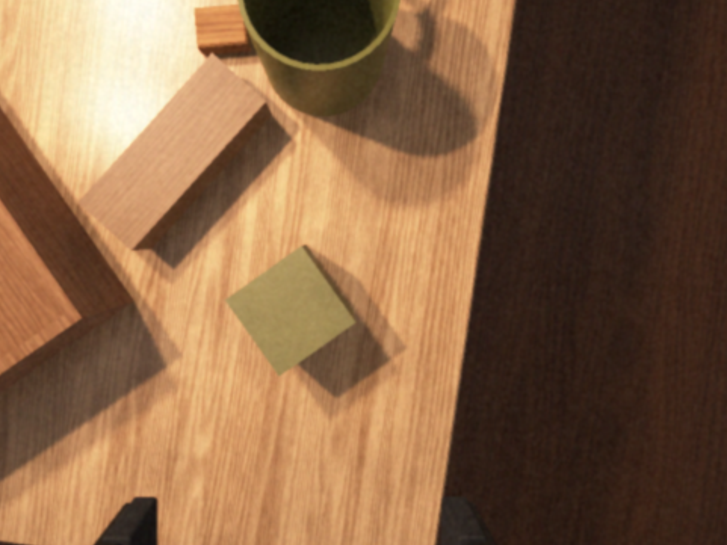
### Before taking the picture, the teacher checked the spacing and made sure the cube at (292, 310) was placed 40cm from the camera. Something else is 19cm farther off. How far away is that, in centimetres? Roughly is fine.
59cm

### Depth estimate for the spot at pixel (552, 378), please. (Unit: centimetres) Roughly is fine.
About 145cm

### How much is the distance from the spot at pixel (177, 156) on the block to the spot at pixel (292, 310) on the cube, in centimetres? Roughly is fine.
About 15cm

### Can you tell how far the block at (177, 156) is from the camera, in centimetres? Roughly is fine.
About 41cm

